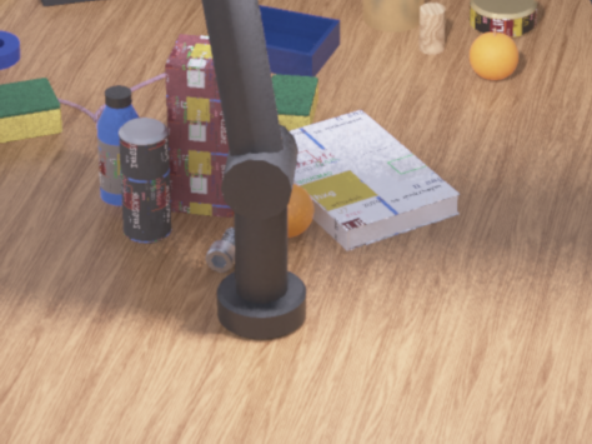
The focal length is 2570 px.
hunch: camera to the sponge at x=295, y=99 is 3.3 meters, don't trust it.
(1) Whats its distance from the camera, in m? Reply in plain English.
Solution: The sponge at x=295, y=99 is at a depth of 3.02 meters.
